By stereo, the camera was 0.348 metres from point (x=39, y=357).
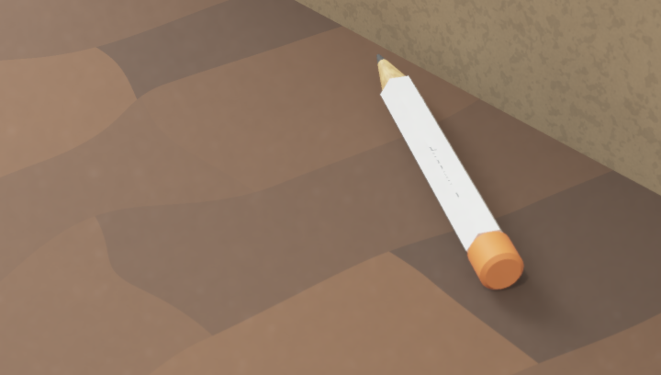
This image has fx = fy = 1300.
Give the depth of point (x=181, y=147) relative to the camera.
about 0.428 metres

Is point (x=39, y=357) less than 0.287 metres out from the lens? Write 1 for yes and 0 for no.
0

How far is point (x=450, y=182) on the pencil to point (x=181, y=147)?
about 0.094 metres

